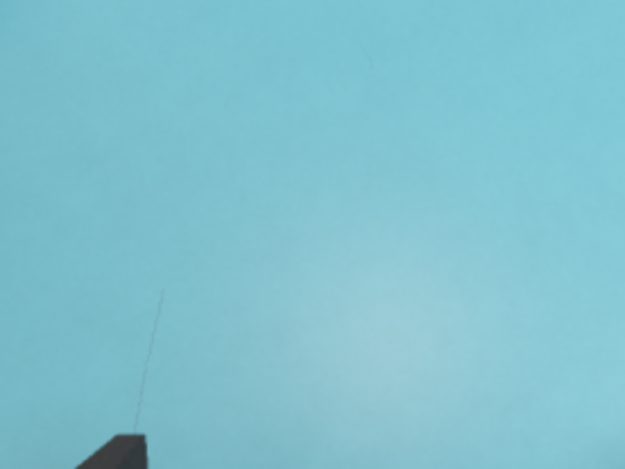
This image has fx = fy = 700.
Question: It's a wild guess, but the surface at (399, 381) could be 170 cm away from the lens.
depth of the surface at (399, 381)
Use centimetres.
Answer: 15.6

